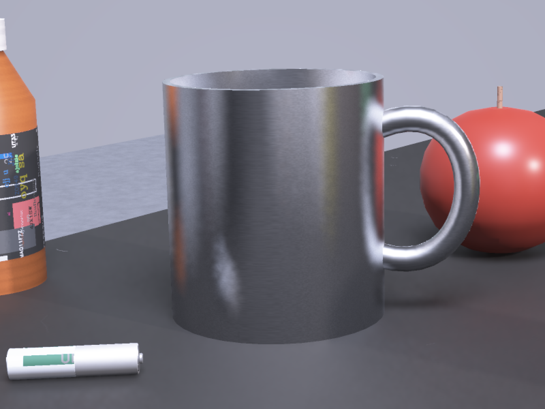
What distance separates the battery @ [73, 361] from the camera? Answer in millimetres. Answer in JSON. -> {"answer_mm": 378}
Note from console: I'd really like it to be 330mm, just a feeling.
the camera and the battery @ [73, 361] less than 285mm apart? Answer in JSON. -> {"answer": false}
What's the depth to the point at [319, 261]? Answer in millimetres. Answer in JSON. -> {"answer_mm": 408}
